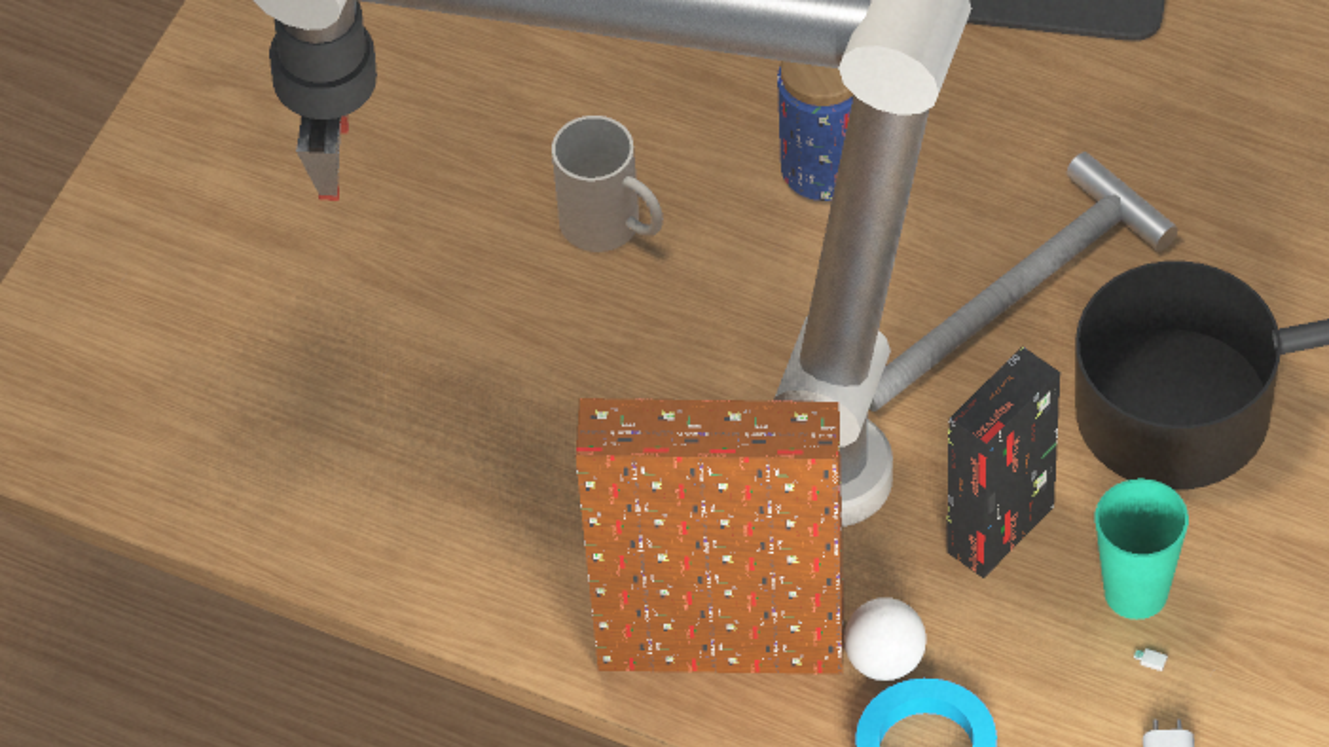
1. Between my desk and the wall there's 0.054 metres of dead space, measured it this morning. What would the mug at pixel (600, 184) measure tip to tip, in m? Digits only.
0.11
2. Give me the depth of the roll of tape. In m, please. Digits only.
3.91
